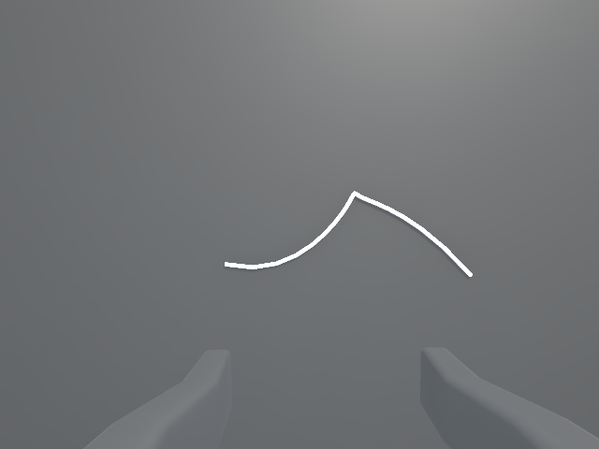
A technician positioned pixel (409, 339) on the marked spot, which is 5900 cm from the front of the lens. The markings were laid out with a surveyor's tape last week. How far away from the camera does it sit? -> It looks closer to 43.5 cm, so I'd double-check that 5900 cm.
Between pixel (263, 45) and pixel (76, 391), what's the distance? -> 44.7 cm
